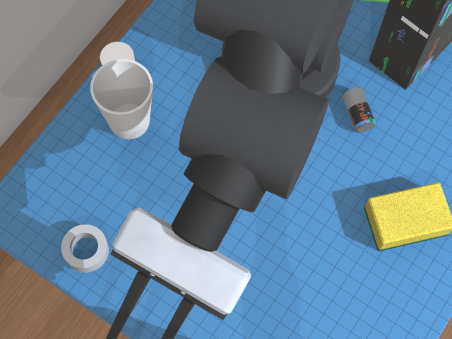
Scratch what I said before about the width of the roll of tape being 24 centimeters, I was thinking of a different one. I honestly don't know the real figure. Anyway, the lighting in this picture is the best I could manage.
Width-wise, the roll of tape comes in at 5 centimeters.
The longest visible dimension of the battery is 5 centimeters.
